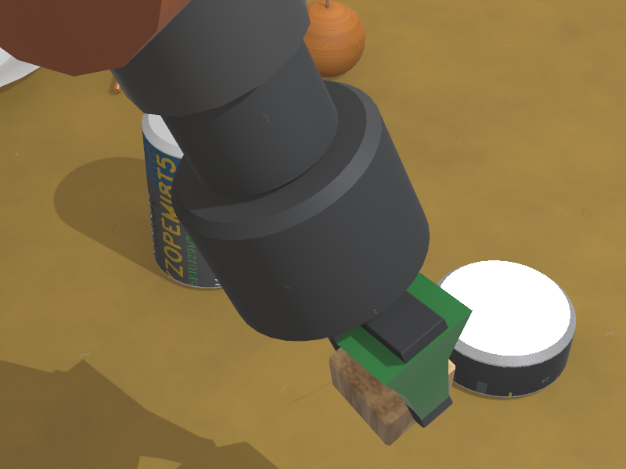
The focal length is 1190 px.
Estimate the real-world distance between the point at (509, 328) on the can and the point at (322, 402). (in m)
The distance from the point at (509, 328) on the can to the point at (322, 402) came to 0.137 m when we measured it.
0.137 m
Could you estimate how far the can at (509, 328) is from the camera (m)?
About 0.812 m
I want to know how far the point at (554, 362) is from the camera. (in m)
About 0.807 m
